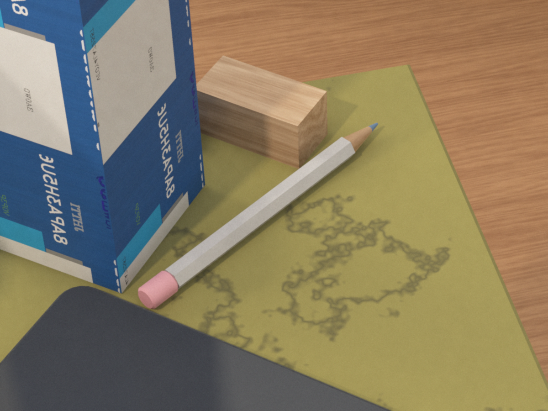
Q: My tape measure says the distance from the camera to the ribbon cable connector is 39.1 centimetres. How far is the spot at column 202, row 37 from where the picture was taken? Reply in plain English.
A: I'd estimate 179.2 centimetres.
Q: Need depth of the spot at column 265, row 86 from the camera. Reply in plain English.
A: It's roughly 76.1 centimetres from the lens.
